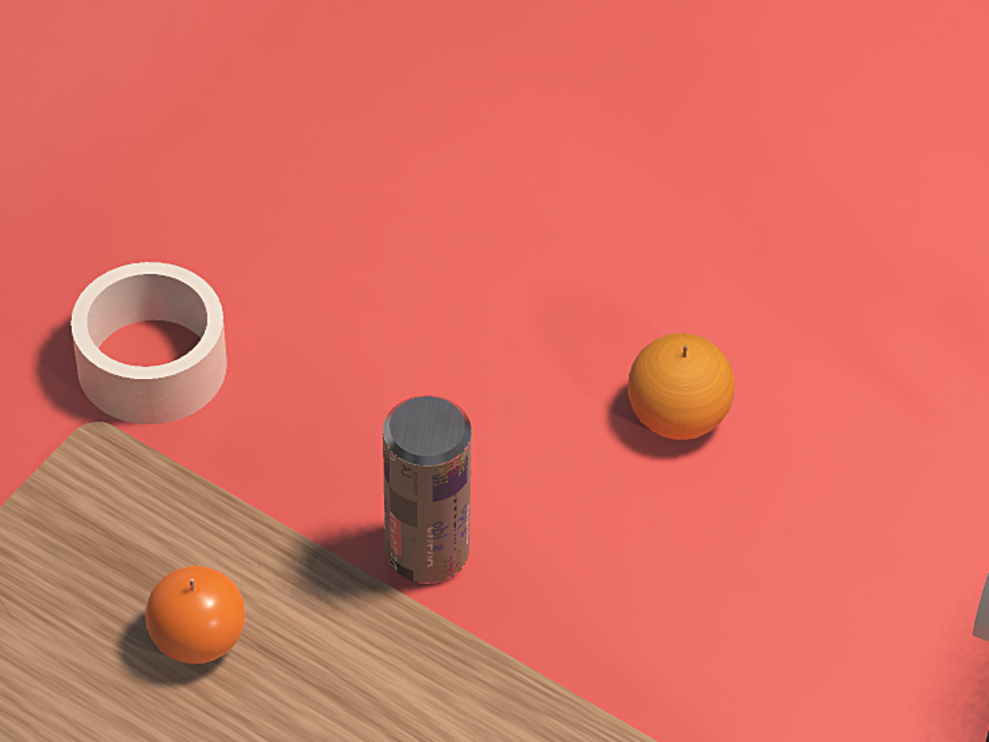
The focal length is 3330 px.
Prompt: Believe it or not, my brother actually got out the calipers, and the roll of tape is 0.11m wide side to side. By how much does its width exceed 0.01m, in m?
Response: 0.1m

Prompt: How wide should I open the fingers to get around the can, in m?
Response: around 0.06m

